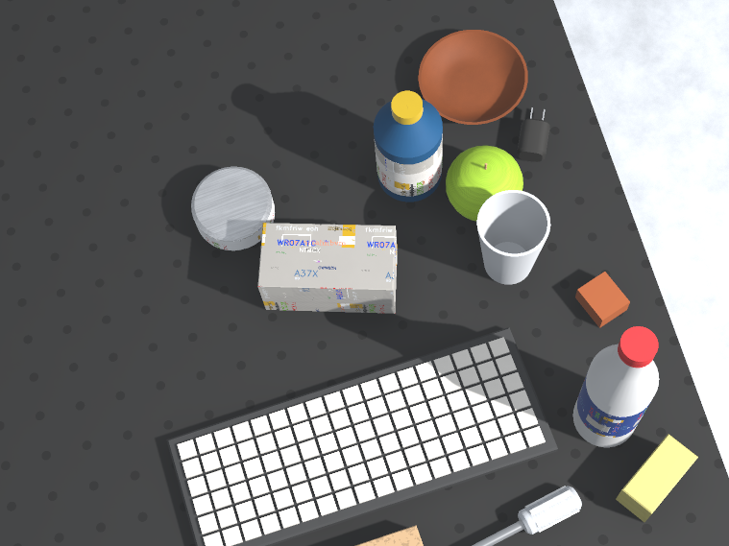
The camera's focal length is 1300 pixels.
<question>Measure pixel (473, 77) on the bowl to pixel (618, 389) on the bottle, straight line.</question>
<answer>440 mm</answer>
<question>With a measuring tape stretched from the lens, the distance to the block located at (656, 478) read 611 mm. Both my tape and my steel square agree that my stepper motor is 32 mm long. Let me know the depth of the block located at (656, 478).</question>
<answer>611 mm</answer>
